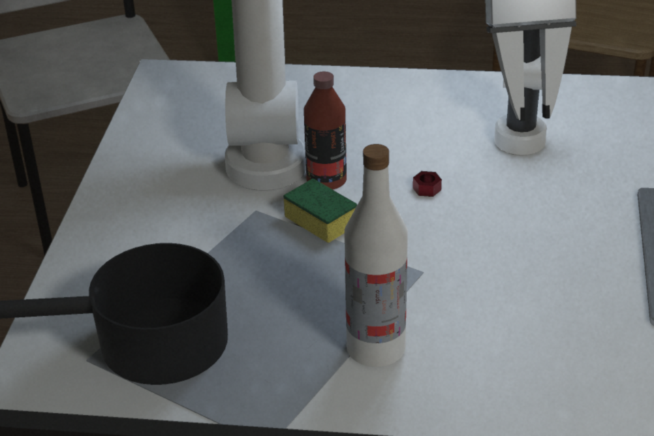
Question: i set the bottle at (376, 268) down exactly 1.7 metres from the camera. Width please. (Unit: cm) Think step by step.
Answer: Distance from the camera ≈ 170.0 cm (given)
Edge pixels: (345, 255), (407, 255)
Span in pixels = 407 − 345 = 62 px
Focal length ≈ 1190 px
Real span = distance from the camera × span in pixels ÷ focal length = 170.0 × 62 ÷ 1190 = 8.9 cm
